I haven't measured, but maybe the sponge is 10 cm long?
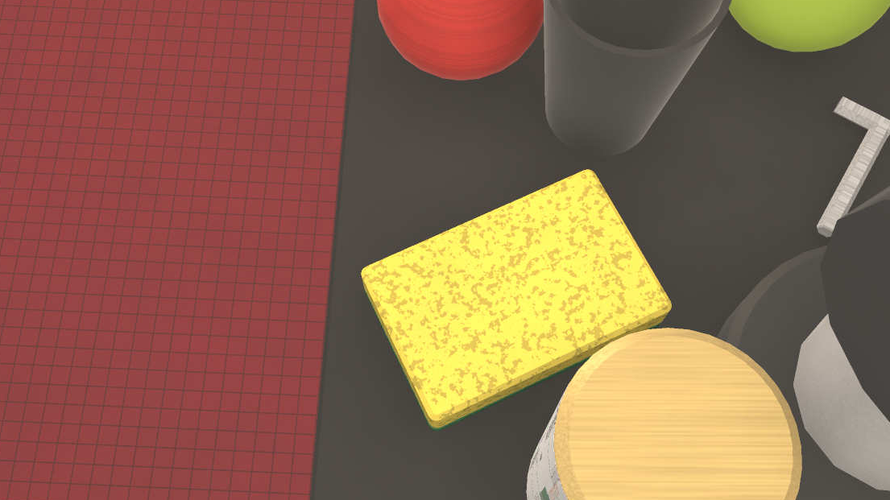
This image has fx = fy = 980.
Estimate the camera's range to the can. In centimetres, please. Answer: 28.8 cm.
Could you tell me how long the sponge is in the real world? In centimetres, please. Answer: 10.9 cm.
